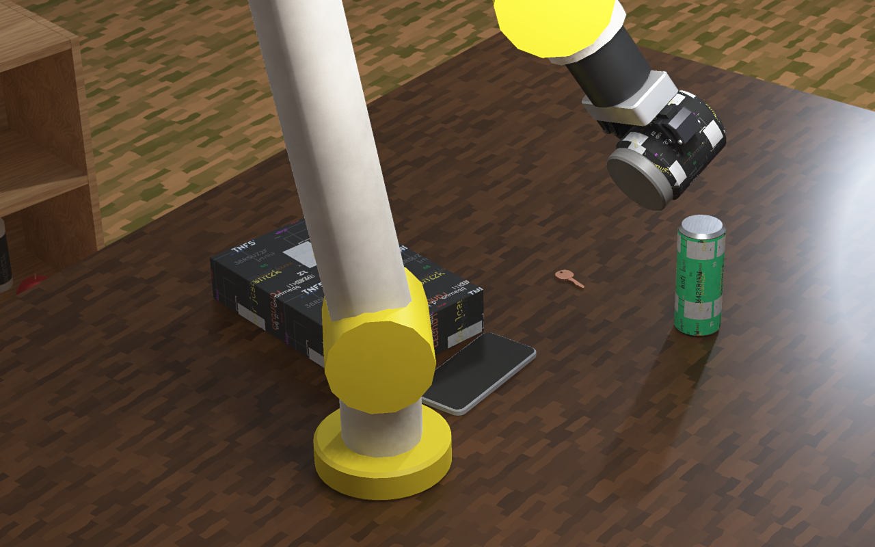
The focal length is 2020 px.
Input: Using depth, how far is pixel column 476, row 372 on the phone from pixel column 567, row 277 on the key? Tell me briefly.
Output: Somewhere around 0.24 m.
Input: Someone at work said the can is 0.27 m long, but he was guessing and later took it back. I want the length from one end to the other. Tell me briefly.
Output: Probably 0.14 m.
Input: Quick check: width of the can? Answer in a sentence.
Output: It's about 0.05 m across.
